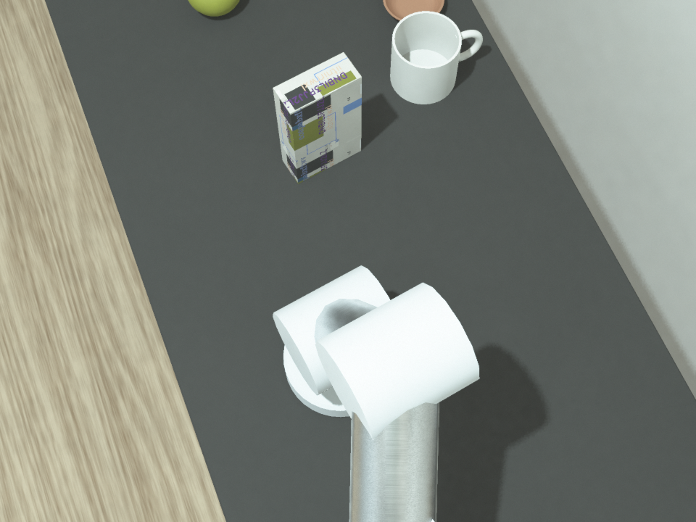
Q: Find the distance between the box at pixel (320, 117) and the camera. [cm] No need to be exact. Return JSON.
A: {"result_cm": 119}
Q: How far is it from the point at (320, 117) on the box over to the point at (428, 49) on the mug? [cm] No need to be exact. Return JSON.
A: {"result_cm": 27}
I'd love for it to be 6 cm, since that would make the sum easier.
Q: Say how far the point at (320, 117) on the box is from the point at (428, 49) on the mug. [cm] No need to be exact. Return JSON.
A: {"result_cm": 27}
